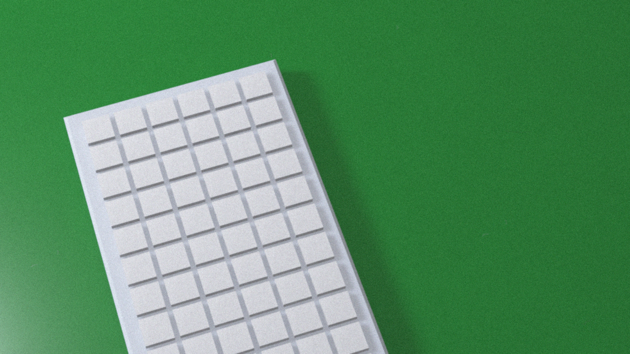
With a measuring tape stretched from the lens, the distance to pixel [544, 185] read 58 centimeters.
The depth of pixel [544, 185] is 58 centimeters.
